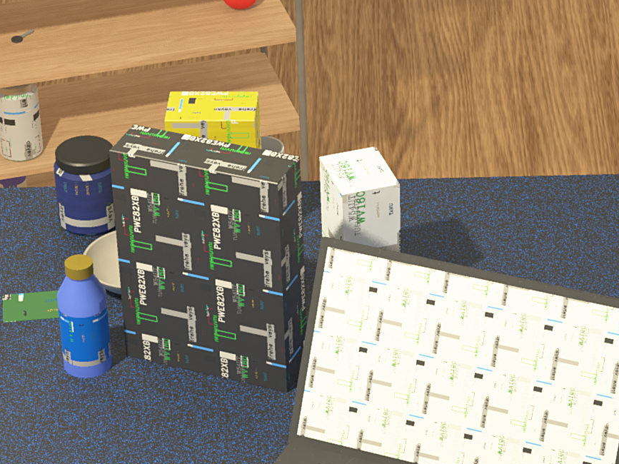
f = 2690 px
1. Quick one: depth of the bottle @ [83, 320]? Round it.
2.9 m
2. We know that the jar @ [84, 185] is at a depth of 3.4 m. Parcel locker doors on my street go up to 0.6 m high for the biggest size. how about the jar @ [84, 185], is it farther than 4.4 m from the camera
no
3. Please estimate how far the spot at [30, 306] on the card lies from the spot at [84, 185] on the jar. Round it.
0.2 m
